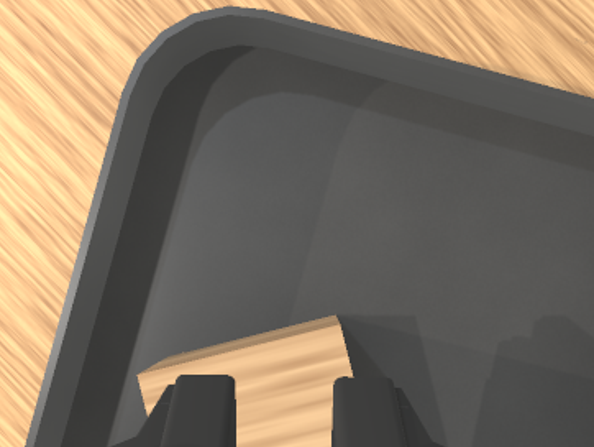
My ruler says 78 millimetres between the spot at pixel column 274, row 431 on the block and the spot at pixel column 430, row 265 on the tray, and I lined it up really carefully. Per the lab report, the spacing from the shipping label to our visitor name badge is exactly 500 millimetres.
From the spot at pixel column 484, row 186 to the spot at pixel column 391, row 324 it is 48 millimetres.
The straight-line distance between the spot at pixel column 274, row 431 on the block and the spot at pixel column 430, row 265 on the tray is 78 millimetres.
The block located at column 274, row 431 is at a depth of 233 millimetres.
